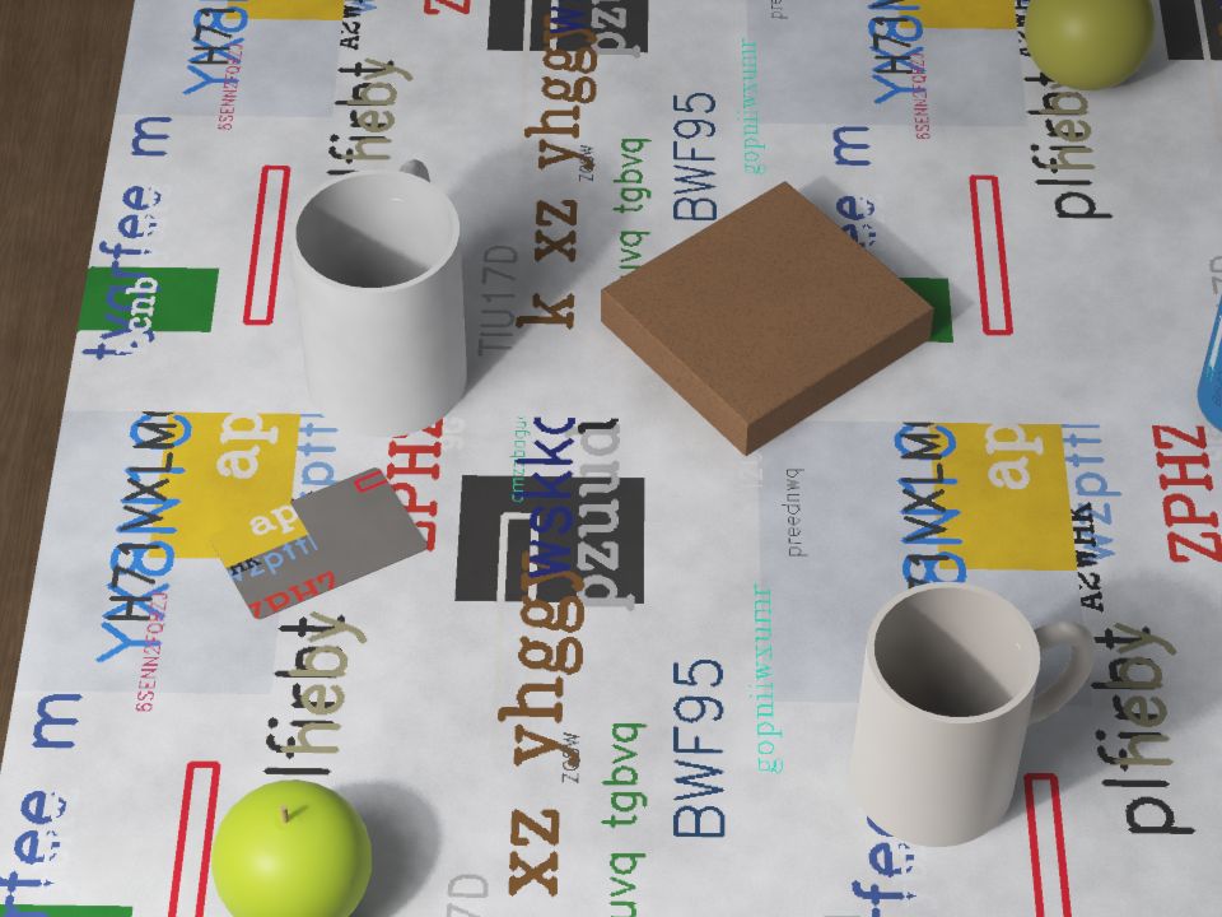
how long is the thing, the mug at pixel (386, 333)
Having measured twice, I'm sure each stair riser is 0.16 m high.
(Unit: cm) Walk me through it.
Distance ≈ 132.6 cm
Edges: (367, 170), (398, 436)
Size in the image = √((398 − 367)² + (436 − 170)²) = 268 px
Focal length ≈ 2870 px
True size = distance × size in the image / focal length = 132.6 × 268 / 2870 = 12.4 cm
